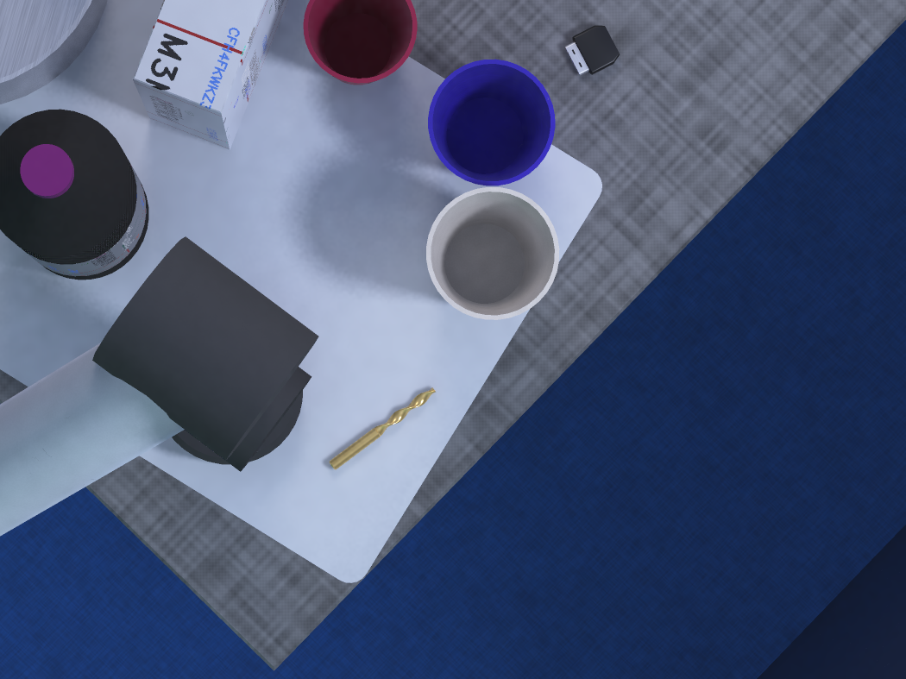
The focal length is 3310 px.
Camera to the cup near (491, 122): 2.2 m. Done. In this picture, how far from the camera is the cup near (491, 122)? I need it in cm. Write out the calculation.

Depth = 220.0 cm (as stated)
So the depth is 220.0 cm.
